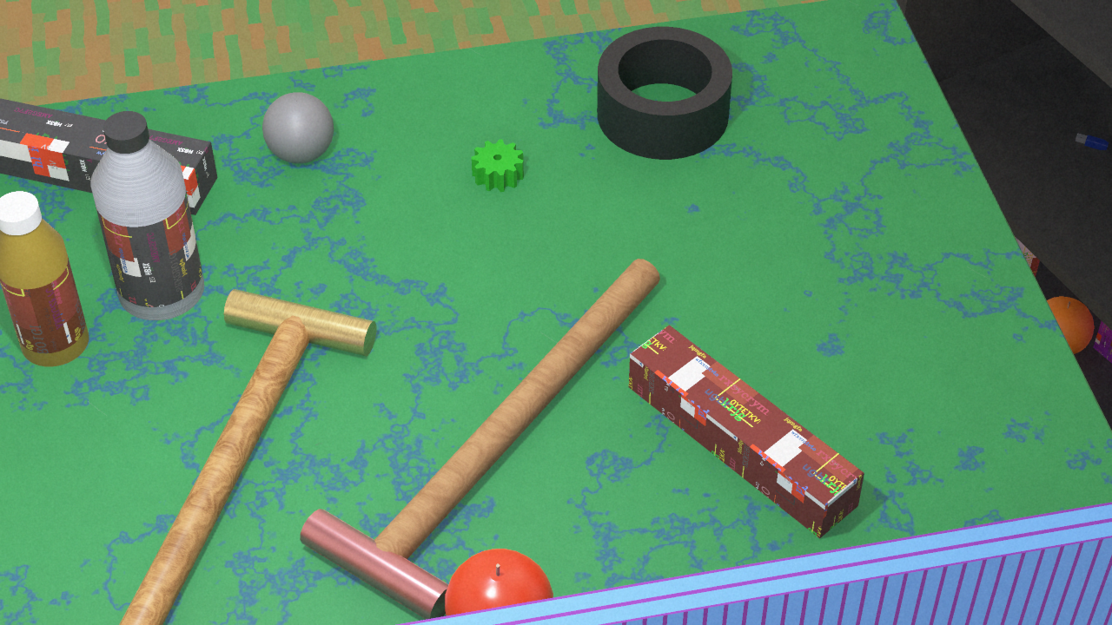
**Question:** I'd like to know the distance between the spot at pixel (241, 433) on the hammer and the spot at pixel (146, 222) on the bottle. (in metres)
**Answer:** 0.17 metres

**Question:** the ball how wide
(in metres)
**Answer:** 0.06 metres

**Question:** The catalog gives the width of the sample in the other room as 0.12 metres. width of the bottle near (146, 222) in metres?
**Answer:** 0.06 metres

